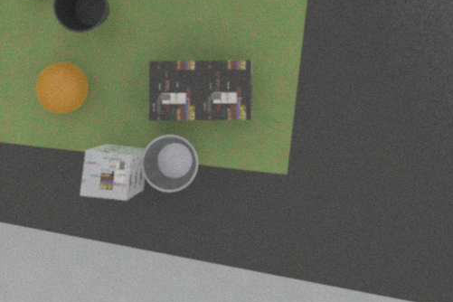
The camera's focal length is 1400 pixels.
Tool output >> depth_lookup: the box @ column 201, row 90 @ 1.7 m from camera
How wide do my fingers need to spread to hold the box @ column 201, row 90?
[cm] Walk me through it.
Depth: about 170.0 cm (given)
Edge pixels: (200, 61), (200, 119)
Apparent size = 119 - 61 = 58 px
Actual size = depth * apparent size / focal length = 170.0 * 58 / 1400 = 7.0 cm
